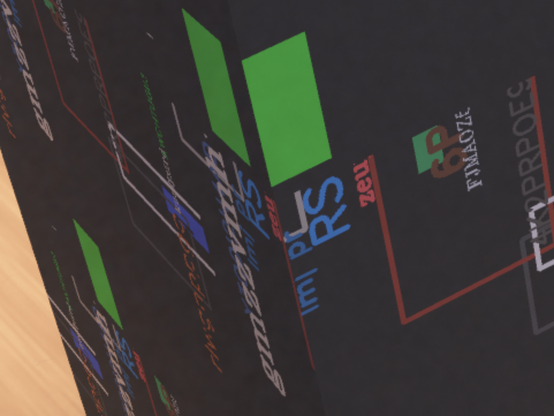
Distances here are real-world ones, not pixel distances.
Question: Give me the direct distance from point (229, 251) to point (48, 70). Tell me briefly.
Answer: Going straight from point (229, 251) to point (48, 70) covers 7.2 centimeters.

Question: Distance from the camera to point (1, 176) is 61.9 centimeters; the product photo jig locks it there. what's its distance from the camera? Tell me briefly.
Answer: The camera sees point (1, 176) at a depth of 61.9 centimeters.

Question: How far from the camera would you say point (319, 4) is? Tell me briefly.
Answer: Measured from the camera, point (319, 4) is 29.1 centimeters away.

